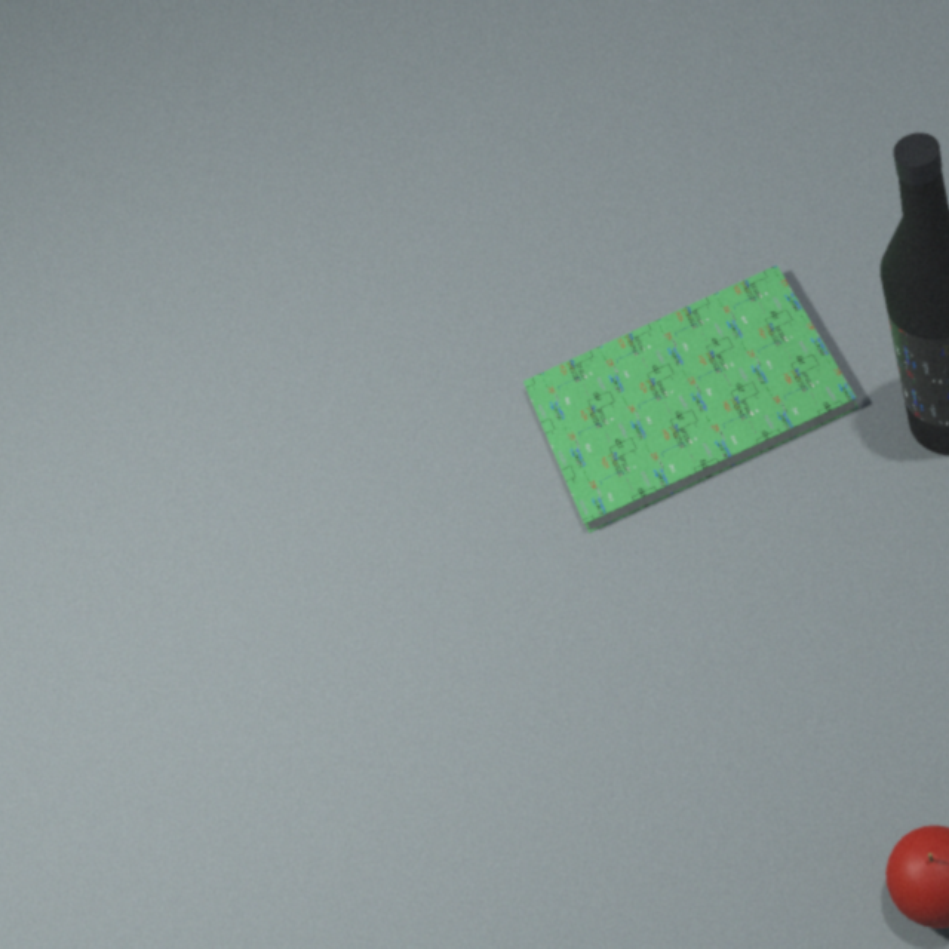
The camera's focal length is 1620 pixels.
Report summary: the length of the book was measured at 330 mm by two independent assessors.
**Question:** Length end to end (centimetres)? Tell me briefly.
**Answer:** 33 cm.

